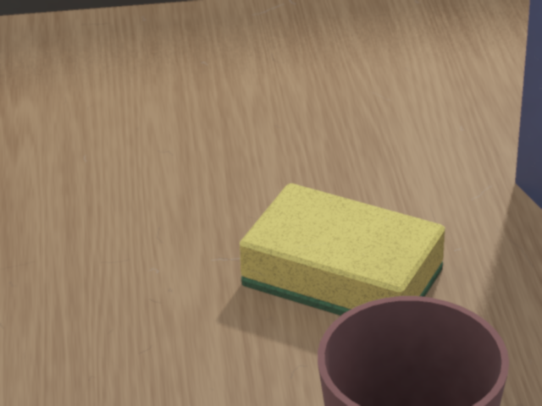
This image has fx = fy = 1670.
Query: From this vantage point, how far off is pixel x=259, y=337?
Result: The camera is 863 millimeters from pixel x=259, y=337.
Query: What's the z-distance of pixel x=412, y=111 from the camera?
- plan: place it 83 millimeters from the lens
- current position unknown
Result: 1029 millimeters.
